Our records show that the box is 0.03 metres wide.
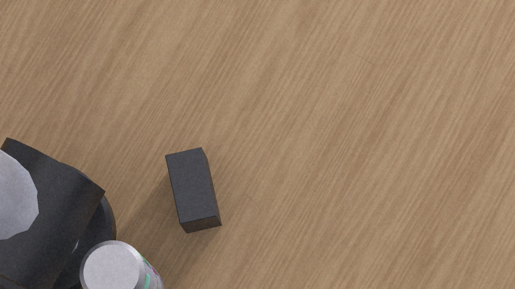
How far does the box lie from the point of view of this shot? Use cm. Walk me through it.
Real size ≈ 3.0 cm (your figure)
Edges: (173, 194), (213, 186)
Size in the image = √((213 − 173)² + (194 − 186)²) = 41 px
Focal length ≈ 1850 px
Distance = focal length × real size / size in the image = 1850 × 3.0 / 41 = 135.4 cm
